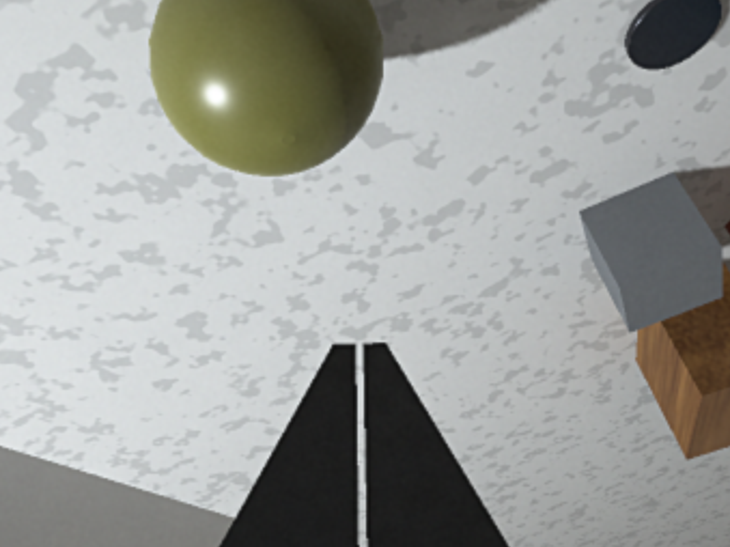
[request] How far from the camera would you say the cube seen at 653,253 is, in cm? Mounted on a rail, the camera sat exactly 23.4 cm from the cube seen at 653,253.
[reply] 23.4 cm
